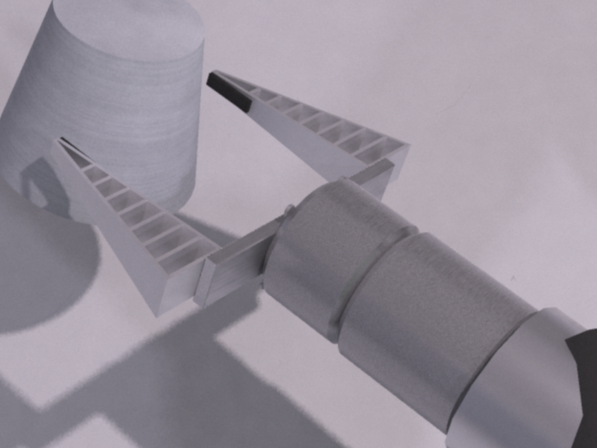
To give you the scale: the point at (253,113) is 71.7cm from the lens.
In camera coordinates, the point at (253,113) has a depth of 71.7cm.
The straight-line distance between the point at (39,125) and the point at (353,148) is 13.6cm.
